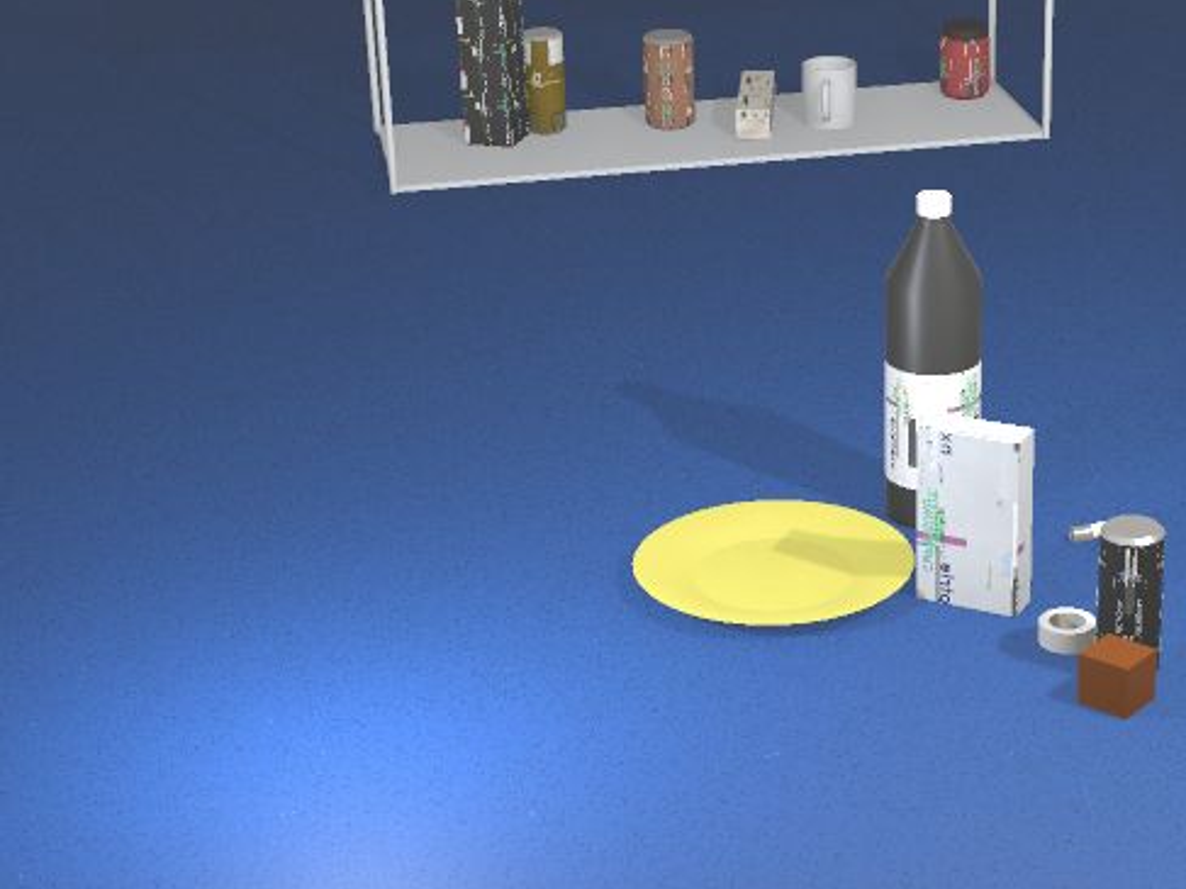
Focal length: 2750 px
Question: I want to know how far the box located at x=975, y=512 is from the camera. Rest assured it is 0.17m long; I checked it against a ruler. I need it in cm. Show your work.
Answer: Real size: about 17.0 cm (your figure)
Edges: (971, 606), (977, 419)
Size in the image = sqrt((977 - 971)^2 + (606 - 419)^2) = 187 px
Distance from the camera = focal length * real size / size in the image = 2750 * 17.0 / 187 = 250.0 cm
